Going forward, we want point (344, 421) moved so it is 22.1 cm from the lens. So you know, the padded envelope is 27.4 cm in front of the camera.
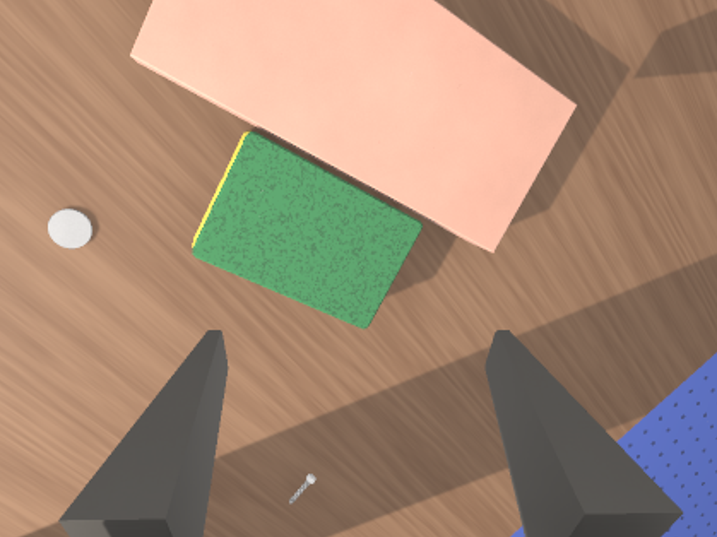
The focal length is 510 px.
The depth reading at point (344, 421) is 30.6 cm.
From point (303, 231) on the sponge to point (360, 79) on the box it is 7.3 cm.
